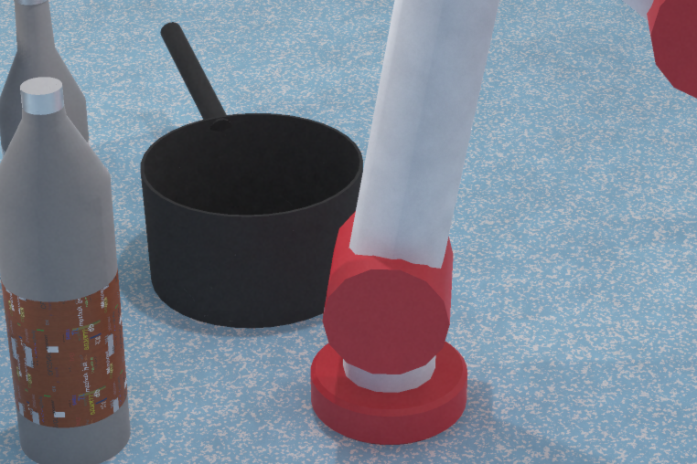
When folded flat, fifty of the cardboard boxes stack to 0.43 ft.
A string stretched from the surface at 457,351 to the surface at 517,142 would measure 1.5 ft.
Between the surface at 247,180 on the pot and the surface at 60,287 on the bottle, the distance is 1.4 ft.
